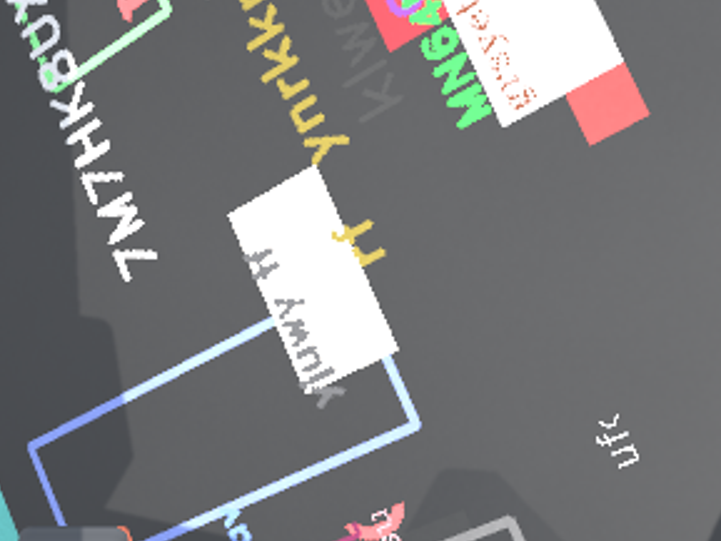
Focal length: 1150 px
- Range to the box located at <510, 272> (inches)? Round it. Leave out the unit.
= 5
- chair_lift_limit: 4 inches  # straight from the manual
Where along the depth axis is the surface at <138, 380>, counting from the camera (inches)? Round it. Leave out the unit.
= 6
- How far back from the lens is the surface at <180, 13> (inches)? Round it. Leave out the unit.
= 6
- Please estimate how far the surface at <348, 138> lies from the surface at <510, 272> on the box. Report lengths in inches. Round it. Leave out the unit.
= 1
